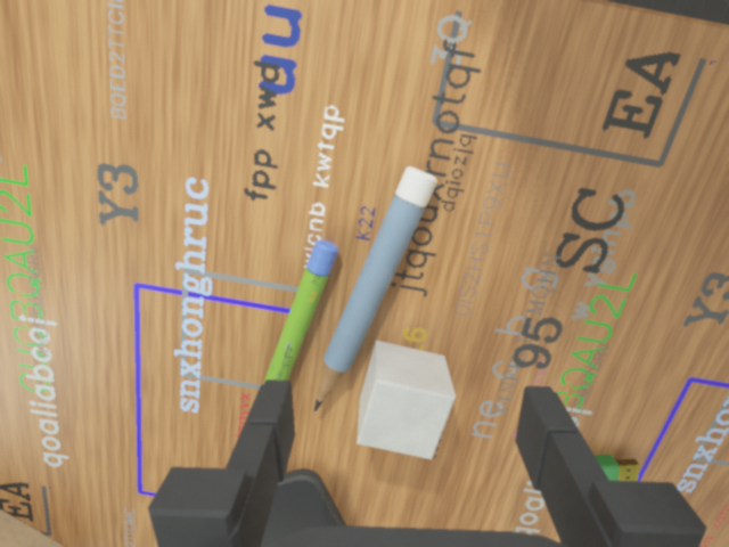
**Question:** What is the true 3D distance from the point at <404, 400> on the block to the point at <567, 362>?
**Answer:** roughly 9.2cm

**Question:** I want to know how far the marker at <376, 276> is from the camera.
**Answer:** roughly 18.9cm

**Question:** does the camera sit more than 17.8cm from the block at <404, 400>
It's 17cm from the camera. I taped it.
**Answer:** no

